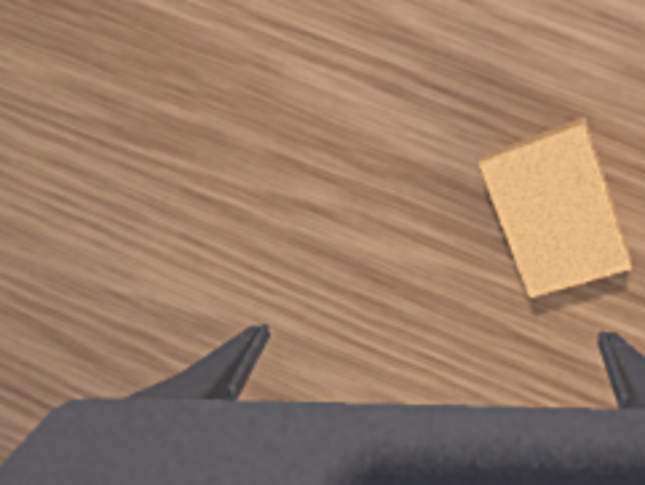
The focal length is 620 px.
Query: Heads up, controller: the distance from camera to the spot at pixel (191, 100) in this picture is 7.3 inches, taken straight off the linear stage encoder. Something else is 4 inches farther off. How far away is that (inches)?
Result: 11.3 inches
